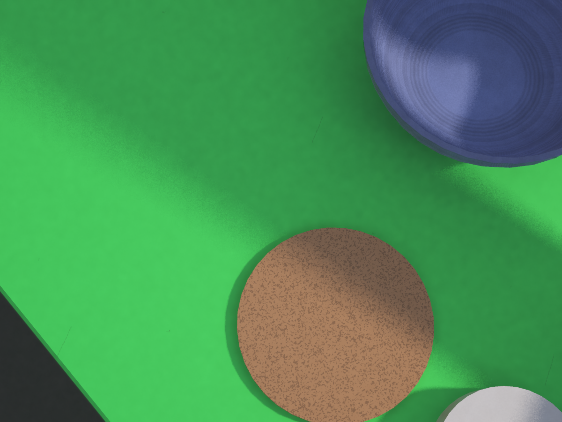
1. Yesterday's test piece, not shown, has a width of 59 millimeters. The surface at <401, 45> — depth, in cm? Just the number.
43.2
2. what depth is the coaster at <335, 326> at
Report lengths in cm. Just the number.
39.6
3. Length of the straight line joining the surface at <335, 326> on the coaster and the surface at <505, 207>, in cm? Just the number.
11.1
